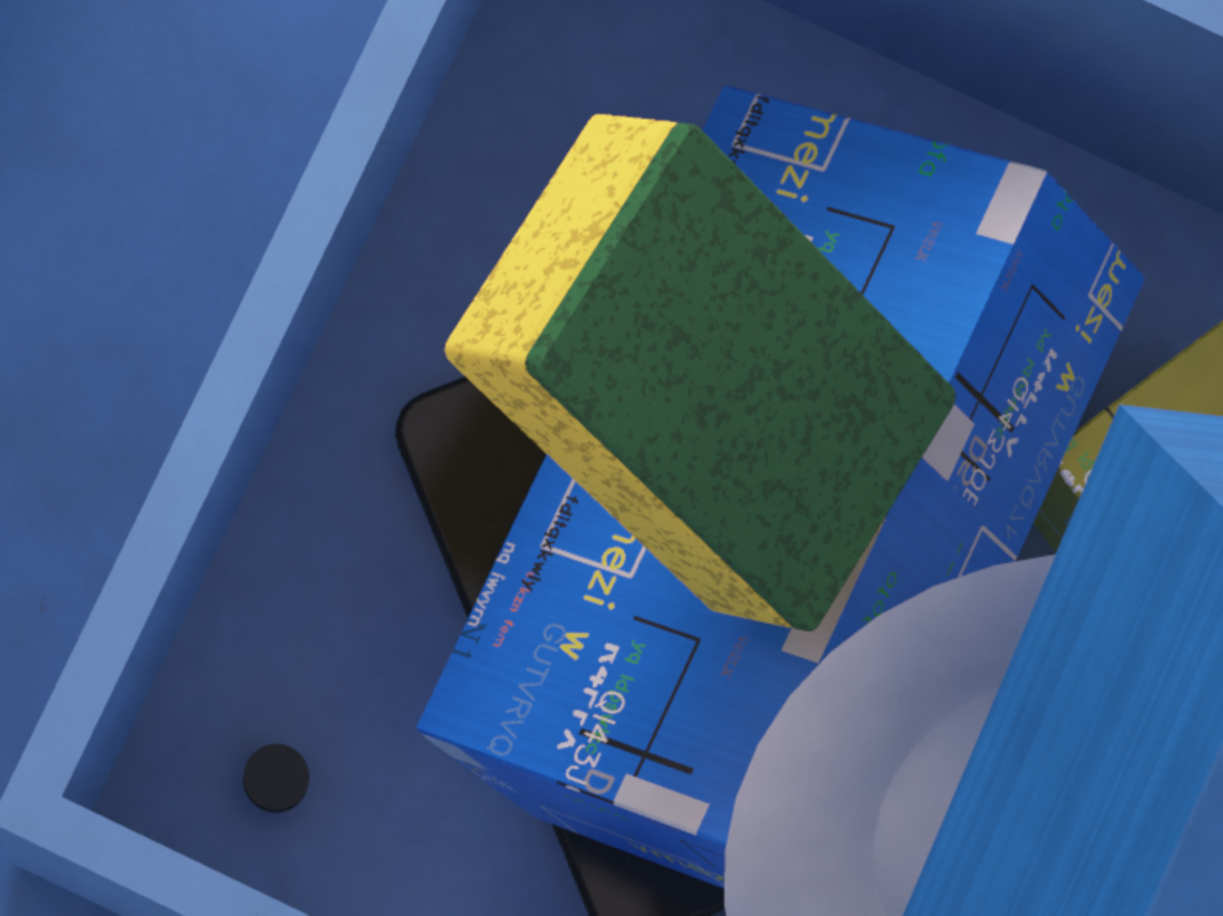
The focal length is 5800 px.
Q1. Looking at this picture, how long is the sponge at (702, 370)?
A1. Around 0.11 m, longest side.

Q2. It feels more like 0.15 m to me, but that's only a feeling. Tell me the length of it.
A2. Estimated 0.11 m.

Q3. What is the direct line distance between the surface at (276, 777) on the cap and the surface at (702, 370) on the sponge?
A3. Looks like 0.21 m.

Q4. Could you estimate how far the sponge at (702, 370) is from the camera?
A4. Looks like 1.32 m.

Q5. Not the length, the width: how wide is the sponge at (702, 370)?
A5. Around 0.08 m, I'd say.

